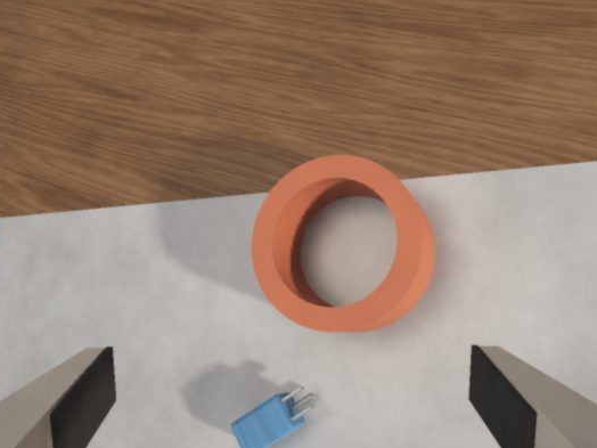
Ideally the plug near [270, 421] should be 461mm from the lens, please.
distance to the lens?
about 333mm

